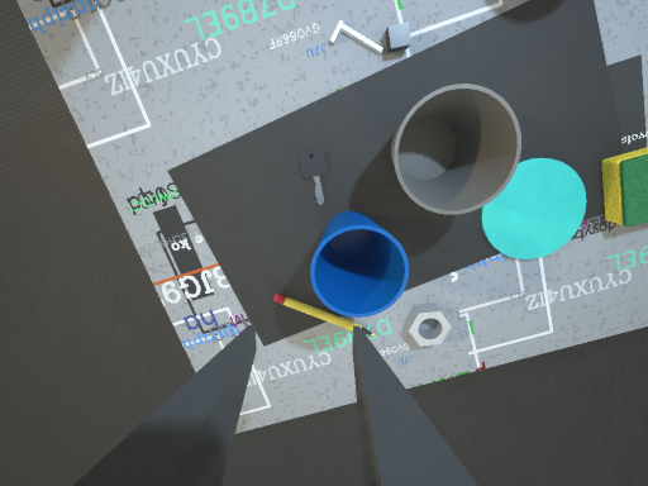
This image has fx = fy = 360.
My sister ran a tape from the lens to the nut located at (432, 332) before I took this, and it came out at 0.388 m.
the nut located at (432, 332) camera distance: 0.388 m
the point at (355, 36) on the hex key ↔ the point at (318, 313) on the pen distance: 0.265 m
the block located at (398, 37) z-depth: 0.301 m
